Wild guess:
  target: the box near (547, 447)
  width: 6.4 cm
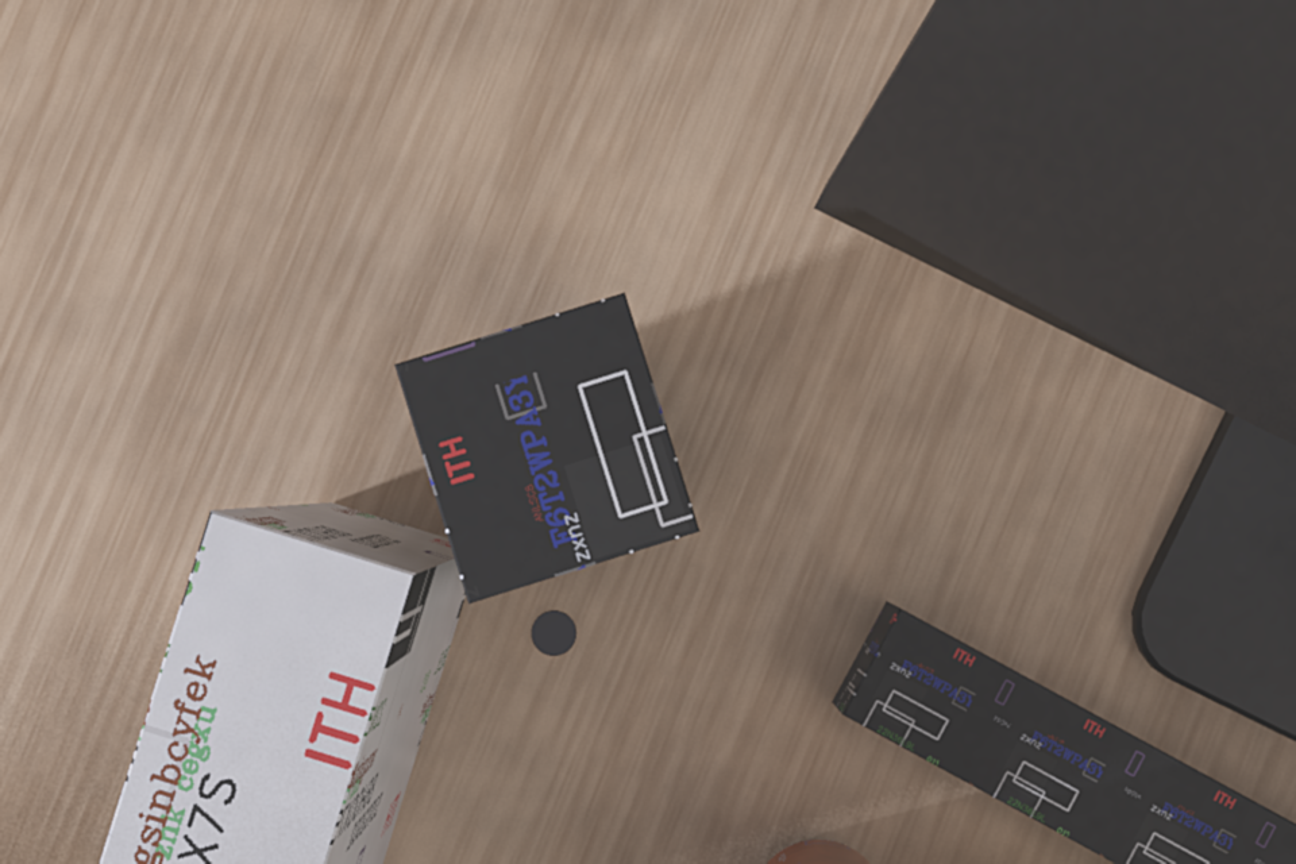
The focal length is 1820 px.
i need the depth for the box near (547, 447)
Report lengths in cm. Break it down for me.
Actual size ~ 6.9 cm
Endpoints: (431, 484), (661, 412)
Size in pixels = sqrt((661 - 431)**2 + (484 - 412)**2) = 241 px
Depth = focal length * actual size / size in pixels = 1820 * 6.9 / 241 = 52.1 cm
